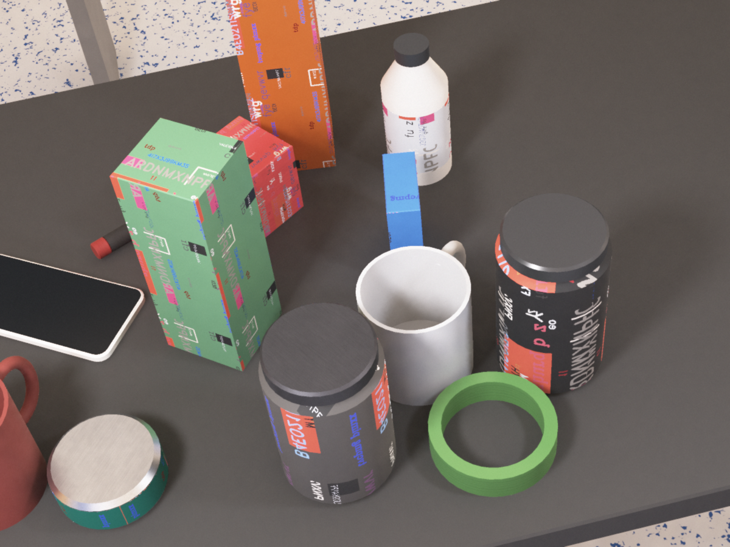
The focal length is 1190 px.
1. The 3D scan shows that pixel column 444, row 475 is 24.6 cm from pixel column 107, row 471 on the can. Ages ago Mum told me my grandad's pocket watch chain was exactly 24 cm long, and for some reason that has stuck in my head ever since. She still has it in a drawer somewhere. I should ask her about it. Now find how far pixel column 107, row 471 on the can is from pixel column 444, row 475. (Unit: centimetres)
24.6 cm
